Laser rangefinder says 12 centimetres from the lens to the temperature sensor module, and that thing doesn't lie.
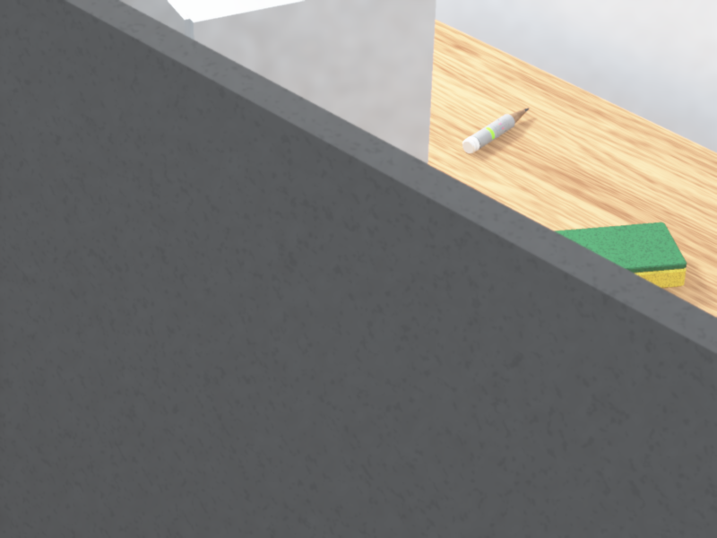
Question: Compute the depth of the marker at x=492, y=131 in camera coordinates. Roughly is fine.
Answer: Approximately 213 centimetres.

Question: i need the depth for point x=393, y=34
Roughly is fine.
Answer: Roughly 147 centimetres from the viewpoint.

